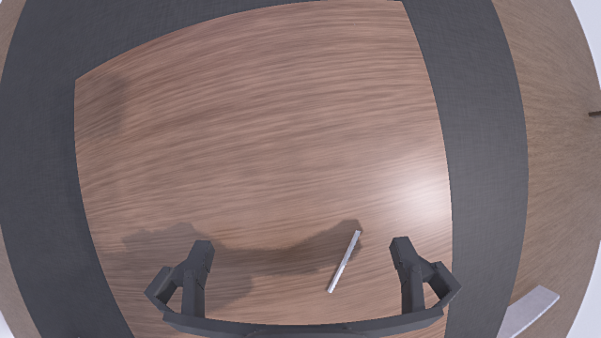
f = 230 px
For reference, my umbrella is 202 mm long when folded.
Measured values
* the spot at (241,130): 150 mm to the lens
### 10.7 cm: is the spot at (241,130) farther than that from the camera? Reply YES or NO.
YES

